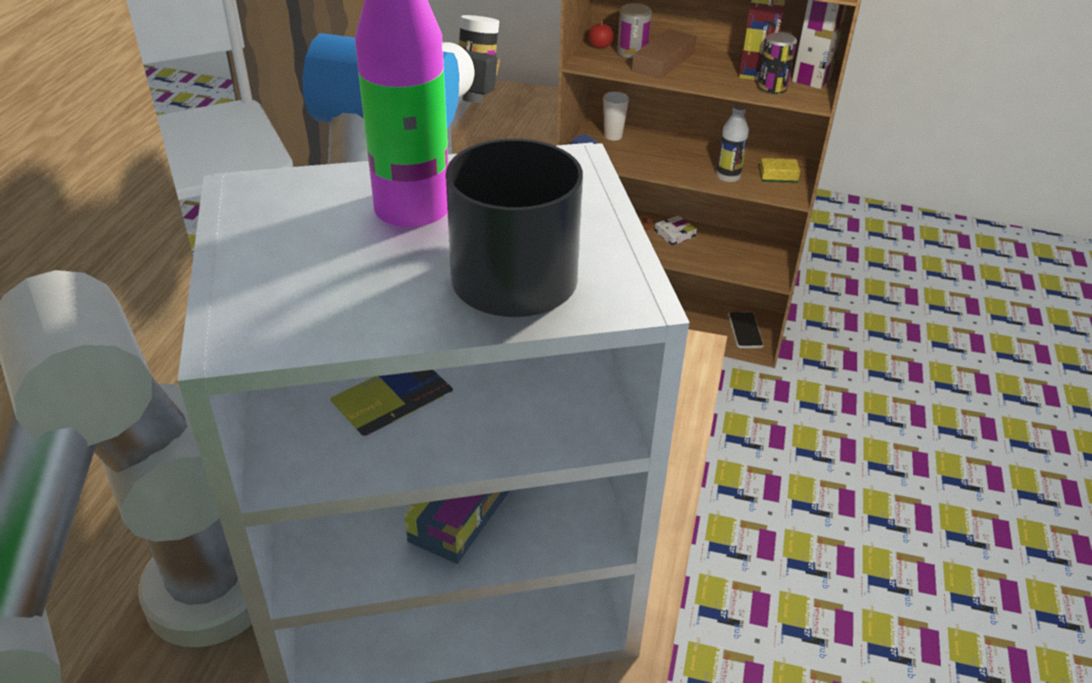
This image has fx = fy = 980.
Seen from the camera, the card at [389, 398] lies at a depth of 31.1 inches.
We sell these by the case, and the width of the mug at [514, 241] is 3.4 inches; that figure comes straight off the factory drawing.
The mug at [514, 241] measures 3.4 inches across.
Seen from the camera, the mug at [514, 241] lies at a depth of 24.3 inches.
